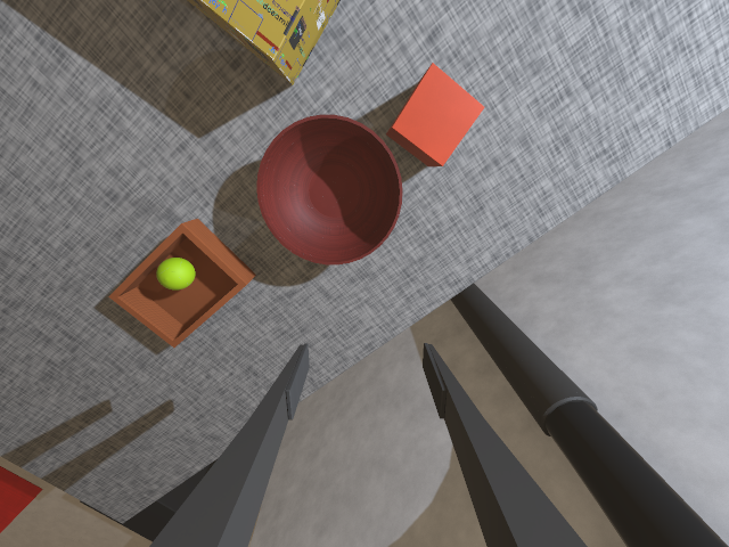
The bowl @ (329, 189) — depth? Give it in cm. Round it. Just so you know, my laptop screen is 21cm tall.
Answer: 34cm
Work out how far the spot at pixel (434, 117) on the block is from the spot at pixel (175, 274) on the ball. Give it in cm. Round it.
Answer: 33cm
